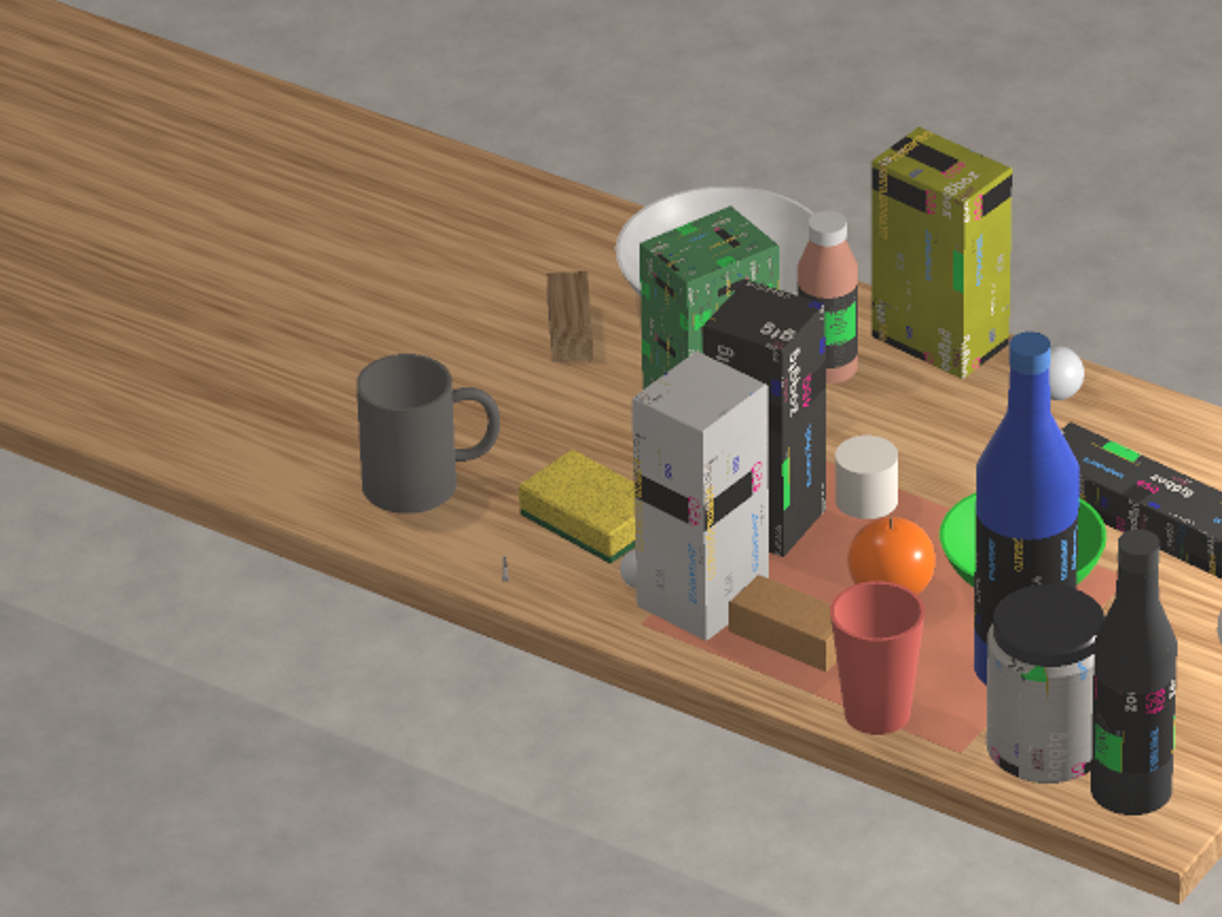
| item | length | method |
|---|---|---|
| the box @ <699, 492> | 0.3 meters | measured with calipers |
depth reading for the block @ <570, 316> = 7.3 meters.
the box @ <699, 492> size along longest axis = 0.3 meters.
